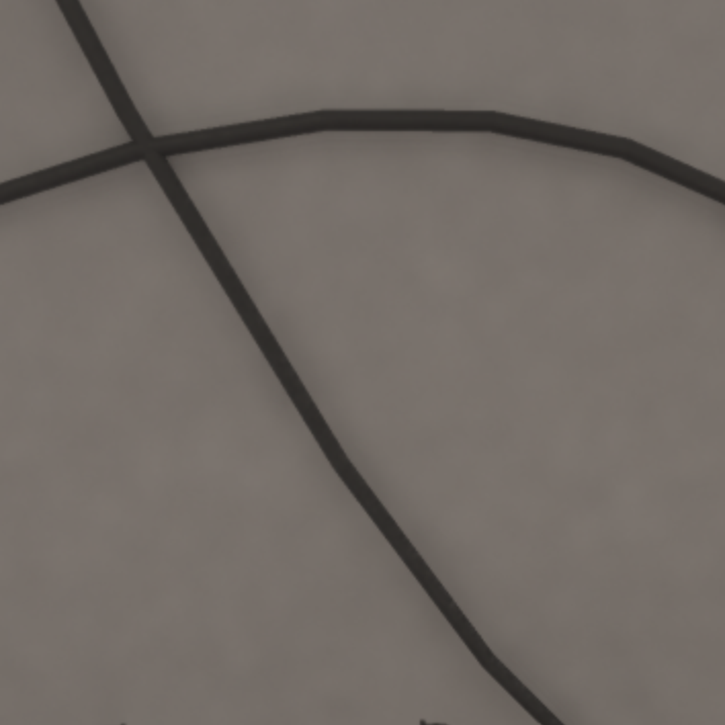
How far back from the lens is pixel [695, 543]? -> 18.6 centimetres.
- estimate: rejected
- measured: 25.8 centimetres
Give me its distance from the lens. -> 25.8 centimetres.
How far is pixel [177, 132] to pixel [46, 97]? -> 3.4 centimetres.
